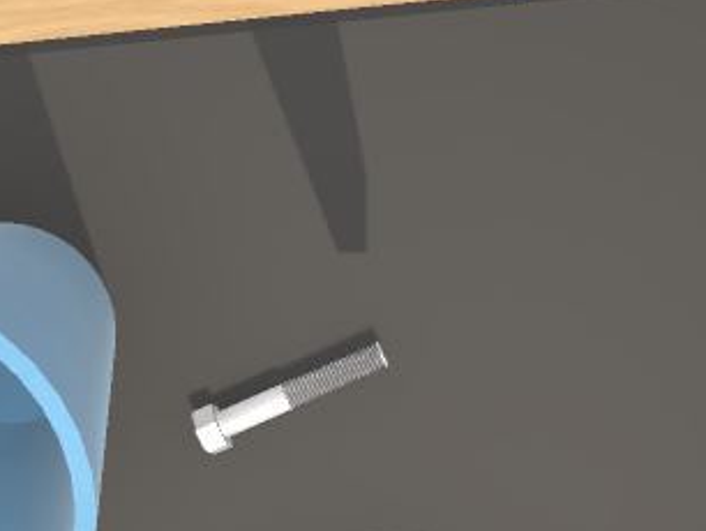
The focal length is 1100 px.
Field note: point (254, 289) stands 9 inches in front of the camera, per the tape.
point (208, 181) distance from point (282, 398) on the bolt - 2 inches
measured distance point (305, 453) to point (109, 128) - 3 inches
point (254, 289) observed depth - 9 inches
